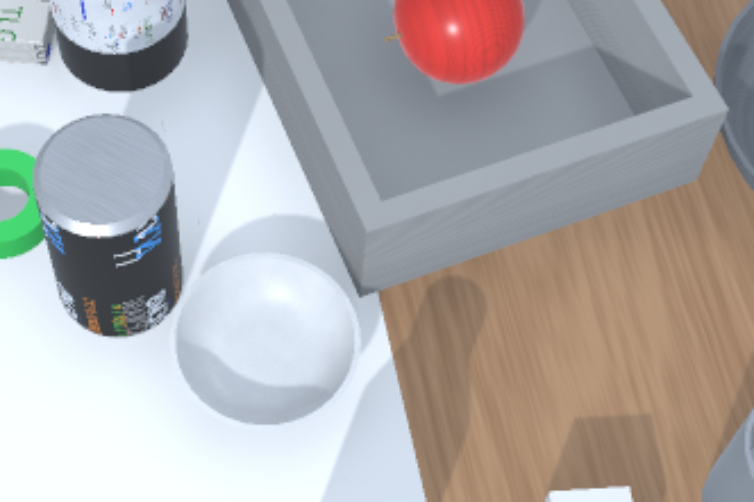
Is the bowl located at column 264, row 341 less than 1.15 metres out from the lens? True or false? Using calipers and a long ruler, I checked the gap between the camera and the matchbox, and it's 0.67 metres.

True

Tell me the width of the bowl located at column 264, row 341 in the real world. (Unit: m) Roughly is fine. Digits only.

0.1

